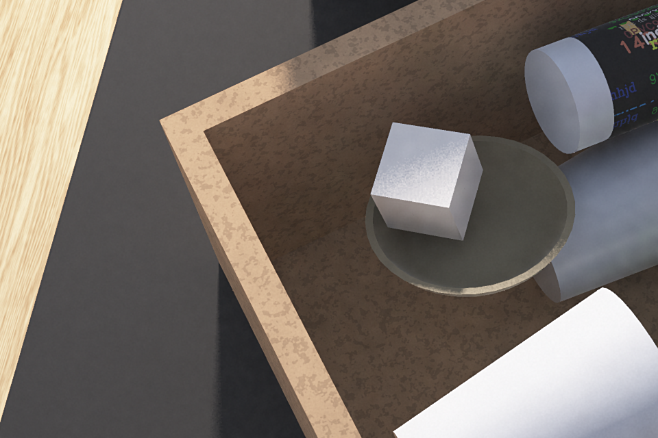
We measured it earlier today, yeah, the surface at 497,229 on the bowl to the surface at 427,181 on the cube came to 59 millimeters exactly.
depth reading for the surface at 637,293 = 807 millimeters
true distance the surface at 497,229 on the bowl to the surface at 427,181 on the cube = 59 millimeters
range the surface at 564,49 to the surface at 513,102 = 98 millimeters
